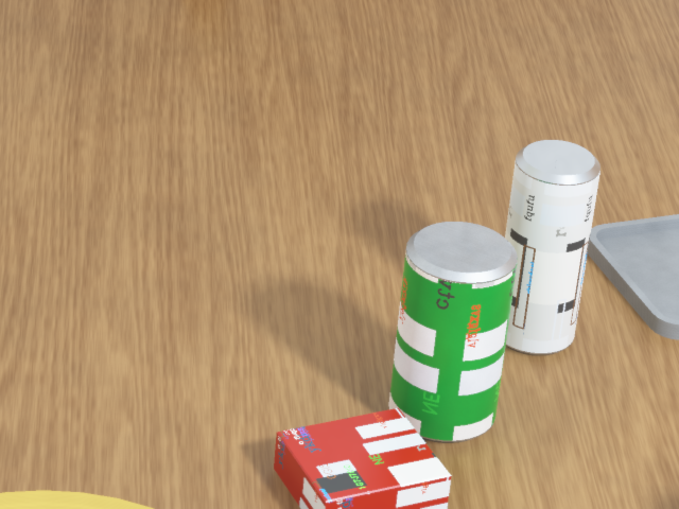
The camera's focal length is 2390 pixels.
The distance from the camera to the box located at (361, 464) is 1.38 metres.
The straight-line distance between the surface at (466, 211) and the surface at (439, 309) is 0.3 metres.
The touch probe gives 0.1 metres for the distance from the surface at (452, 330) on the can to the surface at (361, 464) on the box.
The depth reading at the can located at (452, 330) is 1.45 metres.
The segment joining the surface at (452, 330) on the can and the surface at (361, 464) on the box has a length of 0.1 metres.
